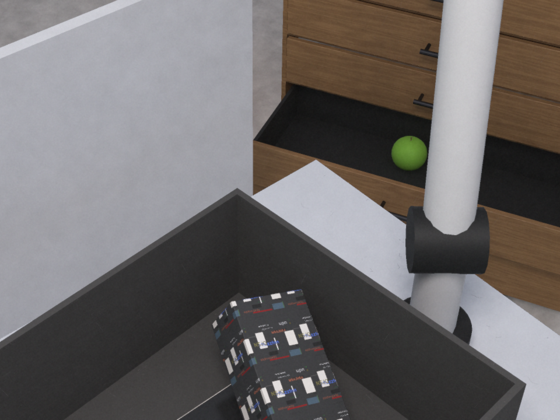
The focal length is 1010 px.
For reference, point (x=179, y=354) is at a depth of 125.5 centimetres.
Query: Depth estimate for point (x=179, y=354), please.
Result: 125.5 centimetres
